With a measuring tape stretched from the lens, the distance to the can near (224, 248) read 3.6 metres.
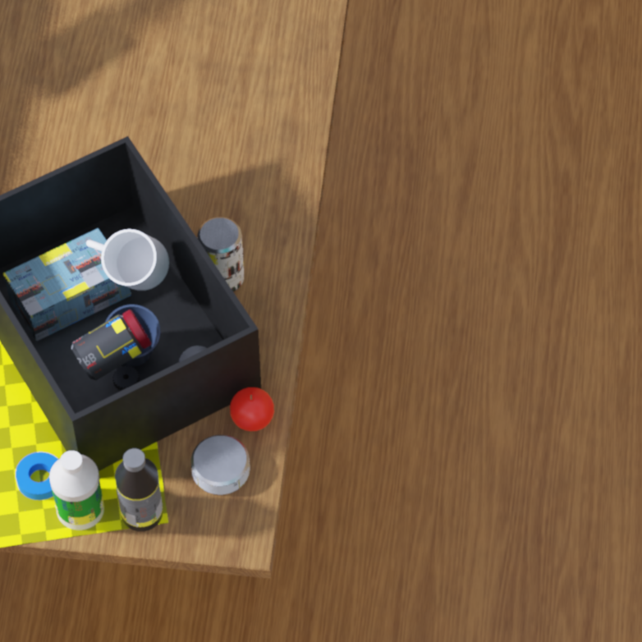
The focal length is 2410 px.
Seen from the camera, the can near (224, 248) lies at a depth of 3.6 metres.
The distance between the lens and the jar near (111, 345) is 3.48 metres.
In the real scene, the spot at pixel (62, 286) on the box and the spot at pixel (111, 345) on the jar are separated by 0.18 metres, point to point.
